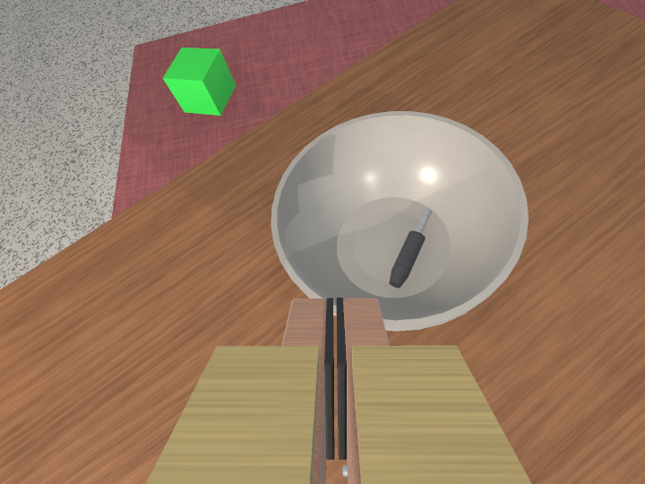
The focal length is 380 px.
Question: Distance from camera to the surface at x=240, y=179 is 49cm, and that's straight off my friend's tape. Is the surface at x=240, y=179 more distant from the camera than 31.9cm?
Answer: yes

